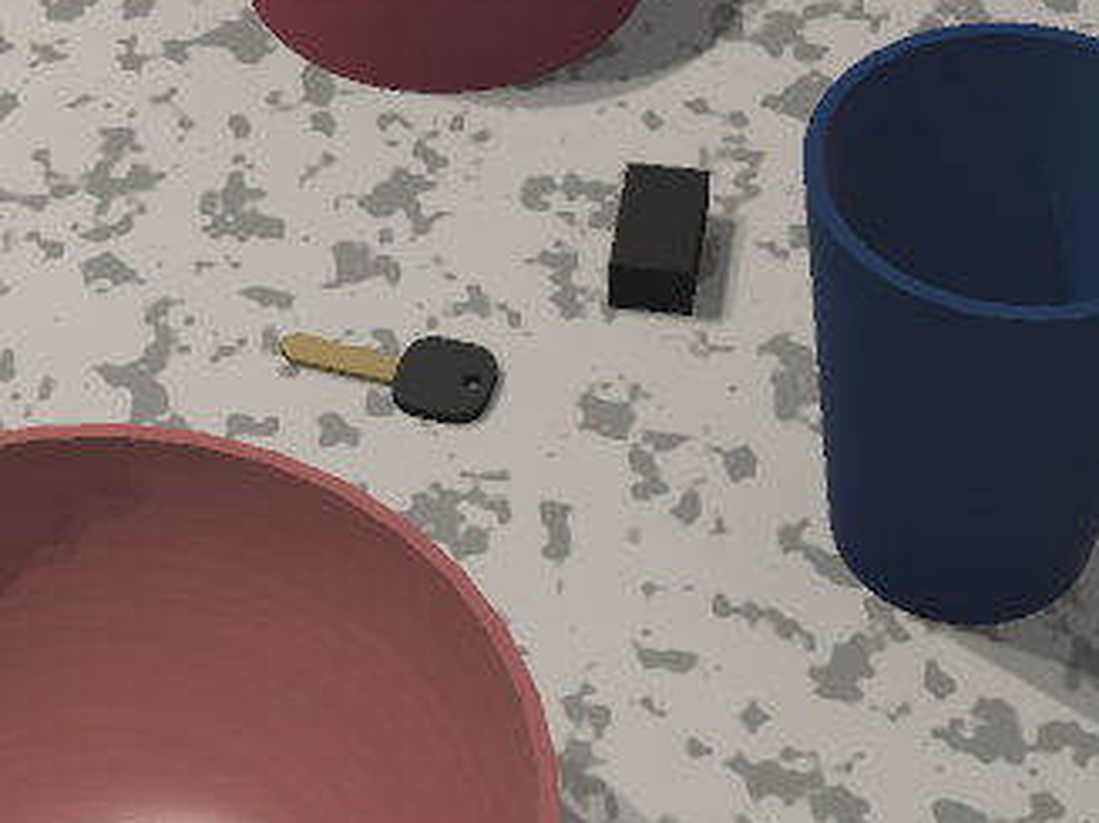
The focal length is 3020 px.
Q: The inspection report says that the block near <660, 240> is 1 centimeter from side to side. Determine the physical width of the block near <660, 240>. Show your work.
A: Actual span = 1.0 cm (from the question)
So the width is 1.0 cm.
